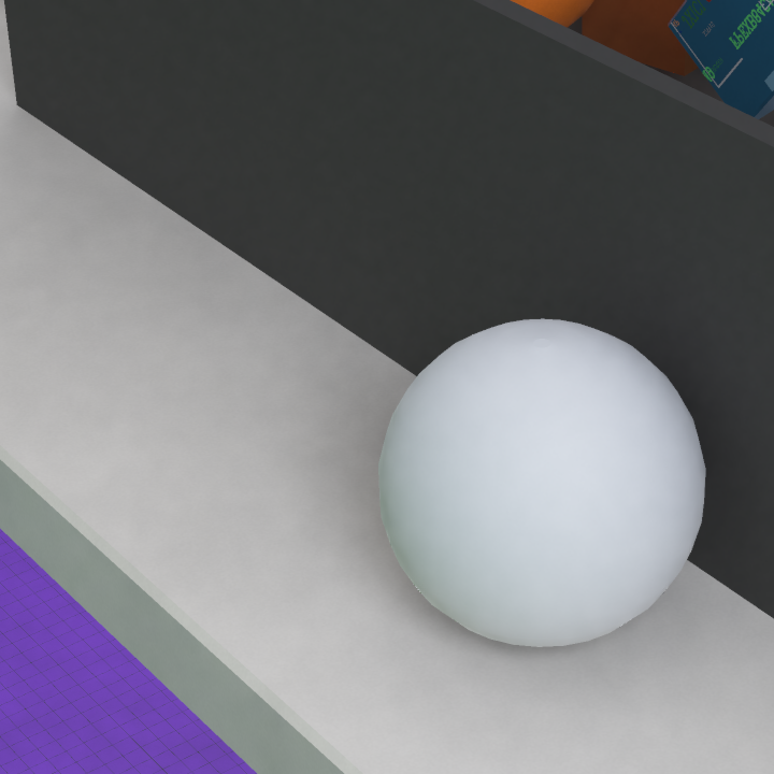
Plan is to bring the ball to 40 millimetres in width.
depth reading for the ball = 512 millimetres
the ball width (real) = 72 millimetres
